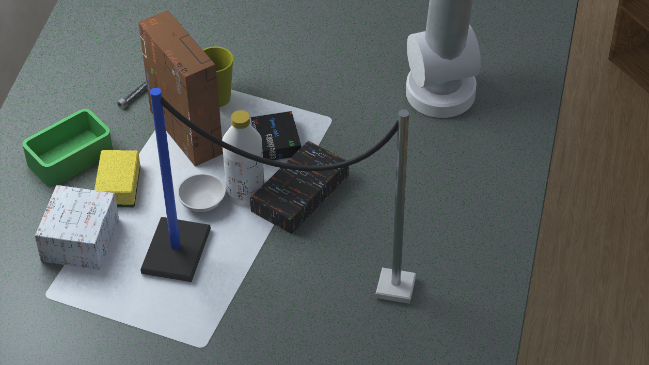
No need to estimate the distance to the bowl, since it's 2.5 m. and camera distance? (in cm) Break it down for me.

Depth = 250.0 cm (your figure)
There's nothing to calculate: the depth is 250.0 cm.
